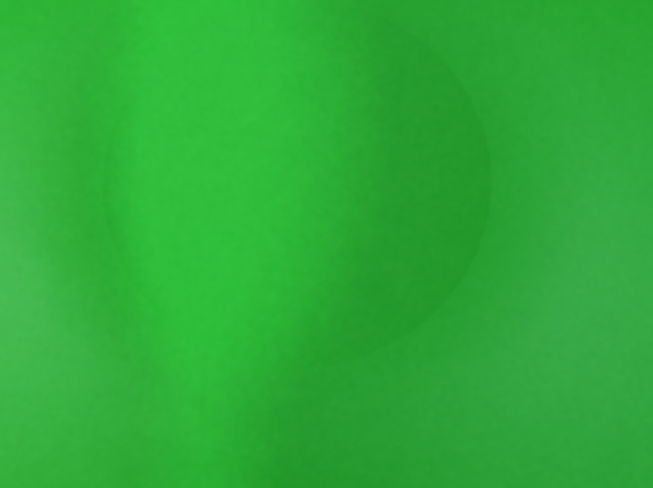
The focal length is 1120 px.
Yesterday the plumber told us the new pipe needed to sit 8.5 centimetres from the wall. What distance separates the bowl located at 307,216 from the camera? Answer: 21.2 centimetres
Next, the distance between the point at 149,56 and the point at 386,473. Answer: 9.3 centimetres
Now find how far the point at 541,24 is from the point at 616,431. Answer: 7.4 centimetres
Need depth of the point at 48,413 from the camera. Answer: 21 centimetres
